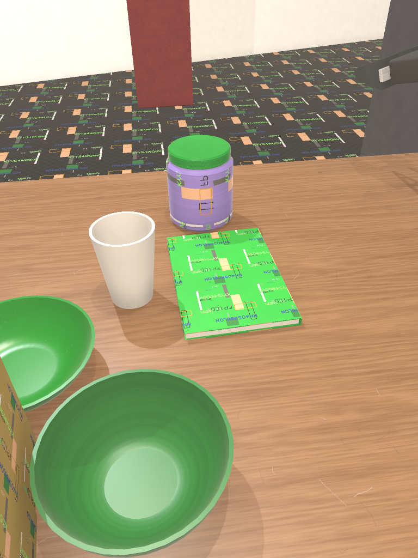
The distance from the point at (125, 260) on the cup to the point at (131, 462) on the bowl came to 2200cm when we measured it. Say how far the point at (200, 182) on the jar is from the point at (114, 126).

about 238.2cm

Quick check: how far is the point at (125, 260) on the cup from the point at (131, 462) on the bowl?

About 19.2cm, going by the photo. Is 2200cm a typo?

